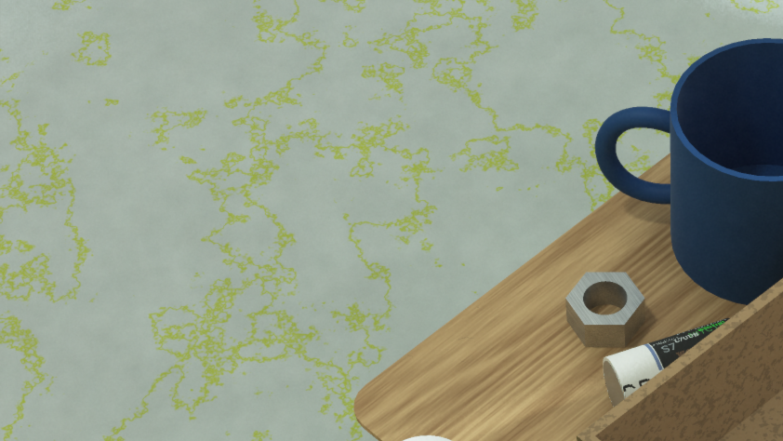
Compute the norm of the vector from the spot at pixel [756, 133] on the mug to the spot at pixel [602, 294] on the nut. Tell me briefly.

roughly 4.5 inches

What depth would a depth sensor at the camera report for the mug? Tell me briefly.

48.7 inches or so.

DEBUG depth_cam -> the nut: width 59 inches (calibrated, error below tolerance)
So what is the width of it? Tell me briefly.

That 59 inches doesn't fit this picture. I'd estimate 1.4 inches.

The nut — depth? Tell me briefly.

Around 47.2 inches.

